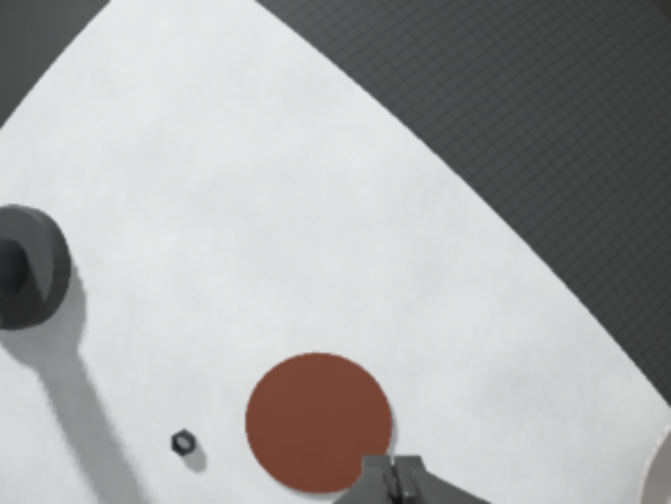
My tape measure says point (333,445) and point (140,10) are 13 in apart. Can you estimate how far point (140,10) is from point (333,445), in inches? Based on your figure, 13 in.
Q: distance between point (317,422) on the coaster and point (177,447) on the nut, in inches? It comes to 3.8 in.
